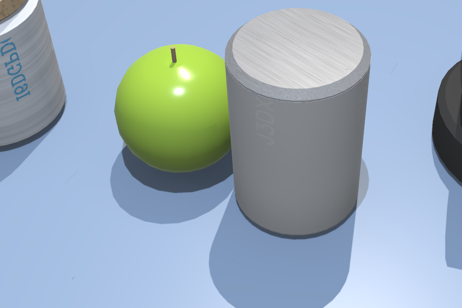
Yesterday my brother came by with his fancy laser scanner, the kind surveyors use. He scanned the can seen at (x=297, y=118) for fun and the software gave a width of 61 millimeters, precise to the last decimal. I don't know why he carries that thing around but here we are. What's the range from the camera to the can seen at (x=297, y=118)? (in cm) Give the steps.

Physical size ≈ 6.1 cm (given)
Edges: (229, 121), (364, 121)
Size in pixels = 364 - 229 = 135 px
Focal length ≈ 740 px
Distance from the camera = focal length × physical size / size in pixels = 740 × 6.1 / 135 = 33.4 cm
